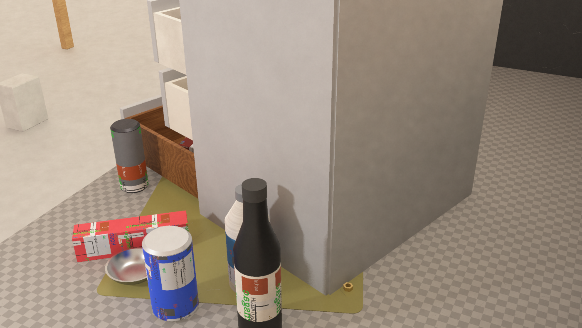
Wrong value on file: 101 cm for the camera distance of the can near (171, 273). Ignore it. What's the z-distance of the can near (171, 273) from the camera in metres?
Around 0.794 metres.
